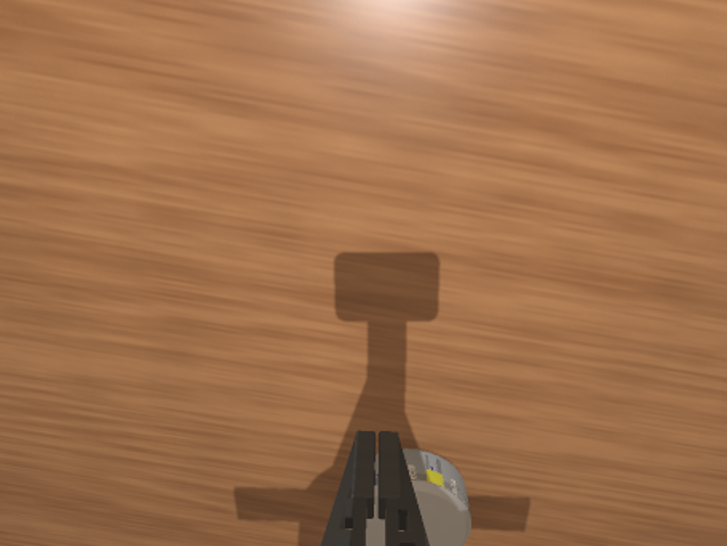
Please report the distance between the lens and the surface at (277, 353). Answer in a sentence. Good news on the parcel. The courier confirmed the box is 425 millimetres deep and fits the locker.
The surface at (277, 353) is at a depth of 298 millimetres.

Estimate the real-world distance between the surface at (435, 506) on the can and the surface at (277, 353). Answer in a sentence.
A string stretched from the surface at (435, 506) on the can to the surface at (277, 353) would measure 144 millimetres.

